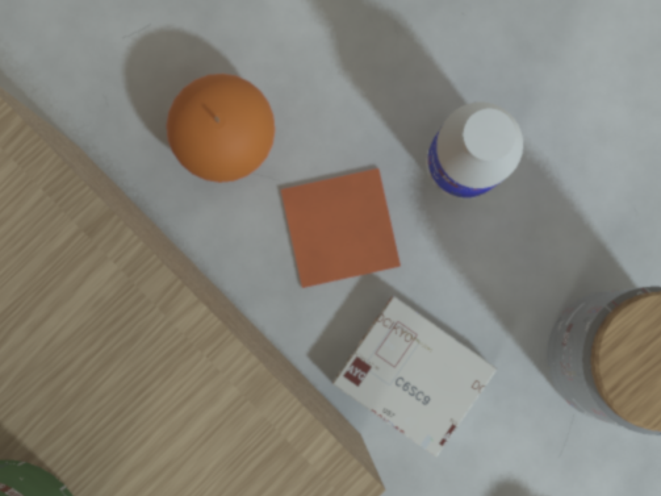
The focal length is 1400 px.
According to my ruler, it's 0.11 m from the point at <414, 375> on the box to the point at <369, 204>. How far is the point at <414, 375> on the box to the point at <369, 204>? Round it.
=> 0.11 m
